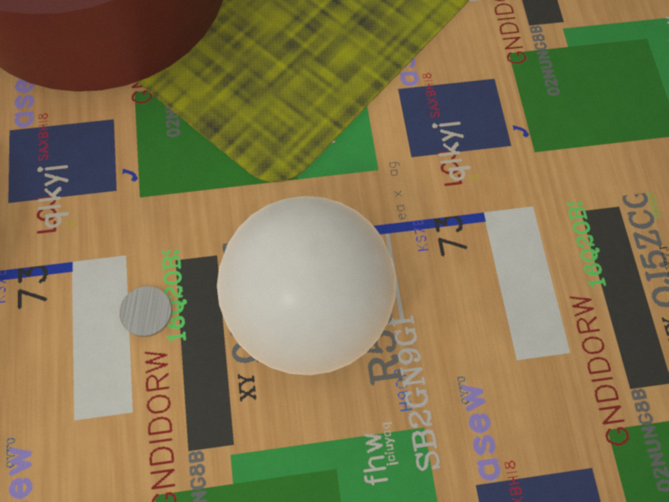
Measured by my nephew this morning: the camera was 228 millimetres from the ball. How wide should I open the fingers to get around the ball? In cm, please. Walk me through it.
Distance ~ 22.8 cm (given)
Endpoints: (221, 261), (391, 310)
Span in pixels = sqrt((391 - 221)**2 + (310 - 261)**2) = 177 px
Focal length ~ 710 px
True span = distance * span in pixels / focal length = 22.8 * 177 / 710 = 5.7 cm
